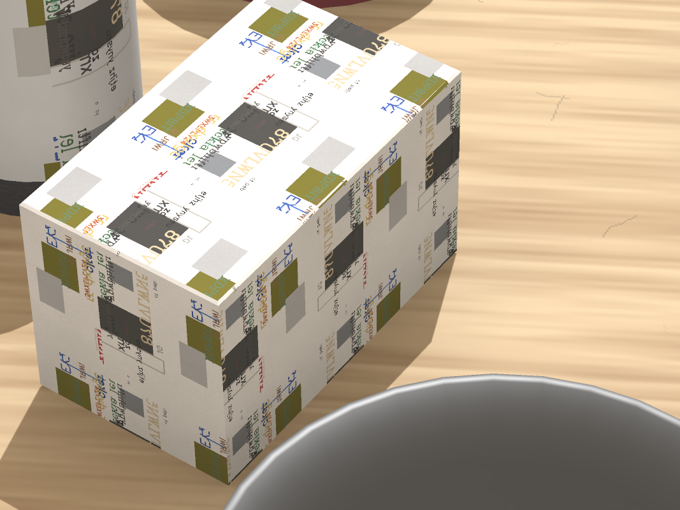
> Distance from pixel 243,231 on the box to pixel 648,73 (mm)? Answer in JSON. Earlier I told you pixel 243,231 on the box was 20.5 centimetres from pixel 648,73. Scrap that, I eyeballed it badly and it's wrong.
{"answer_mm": 210}
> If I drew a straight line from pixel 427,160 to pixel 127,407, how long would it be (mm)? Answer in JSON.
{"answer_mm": 113}
